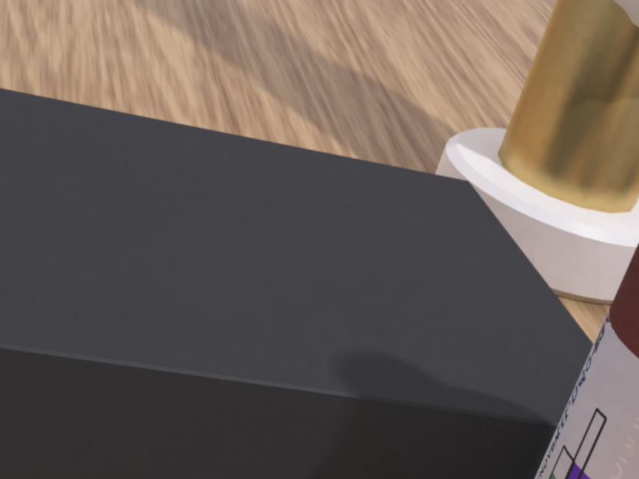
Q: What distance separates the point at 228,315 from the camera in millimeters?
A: 441
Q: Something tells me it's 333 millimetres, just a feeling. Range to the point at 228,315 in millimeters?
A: 441
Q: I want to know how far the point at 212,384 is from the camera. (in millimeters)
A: 409
